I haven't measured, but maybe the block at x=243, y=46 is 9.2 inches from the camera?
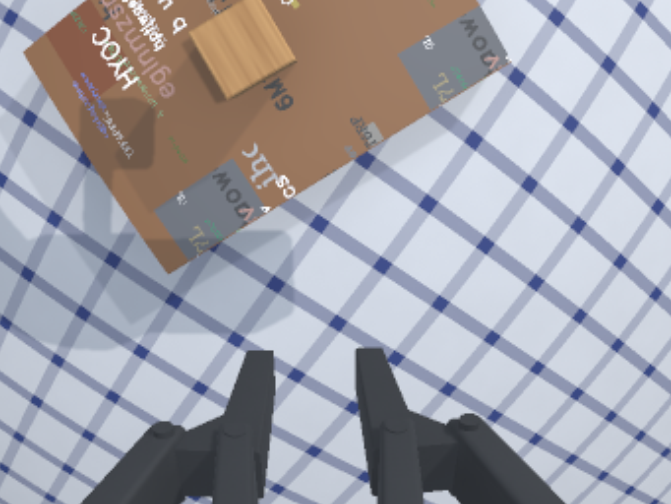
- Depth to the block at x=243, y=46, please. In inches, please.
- 9.3 inches
